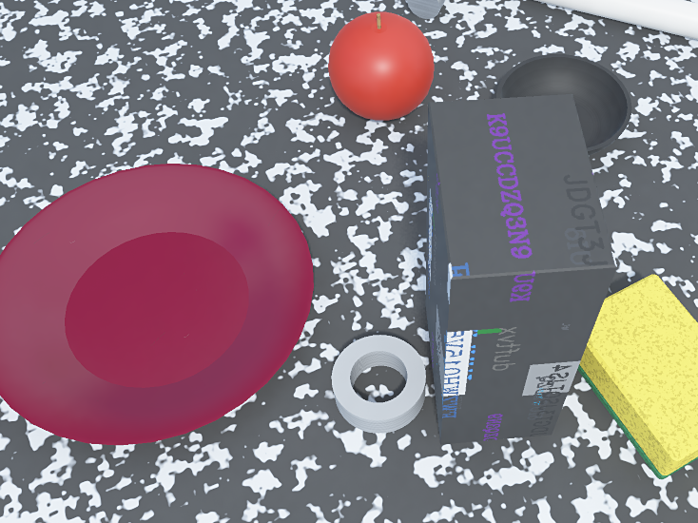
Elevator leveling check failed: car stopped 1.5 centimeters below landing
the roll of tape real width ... 5 centimeters
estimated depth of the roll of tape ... 45 centimeters
